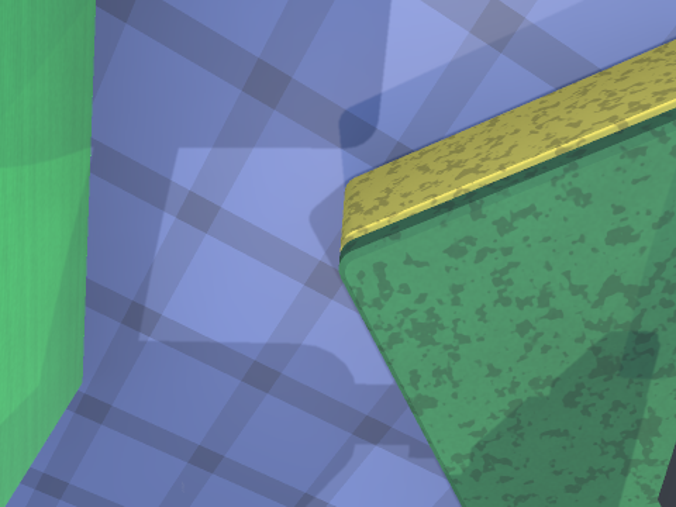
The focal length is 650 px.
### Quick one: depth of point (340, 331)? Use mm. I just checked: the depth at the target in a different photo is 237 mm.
145 millimetres

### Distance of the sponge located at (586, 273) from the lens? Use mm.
96 millimetres

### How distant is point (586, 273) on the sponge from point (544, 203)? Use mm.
14 millimetres

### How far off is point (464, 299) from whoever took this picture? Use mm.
99 millimetres

